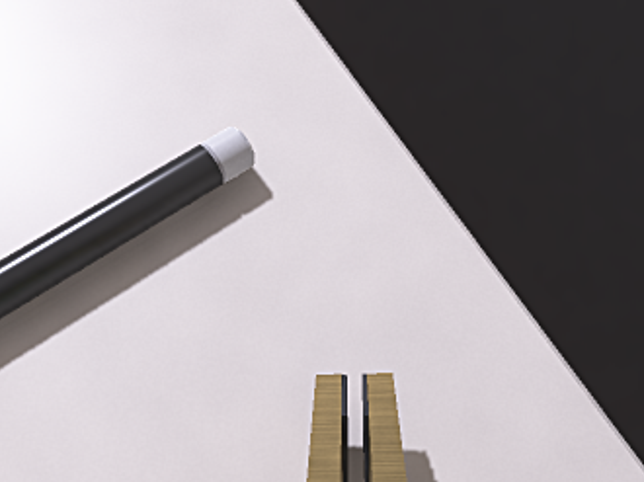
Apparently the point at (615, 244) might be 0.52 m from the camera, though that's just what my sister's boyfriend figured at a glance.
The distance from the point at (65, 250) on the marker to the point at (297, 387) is 0.06 m.
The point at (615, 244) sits 0.71 m from the camera.
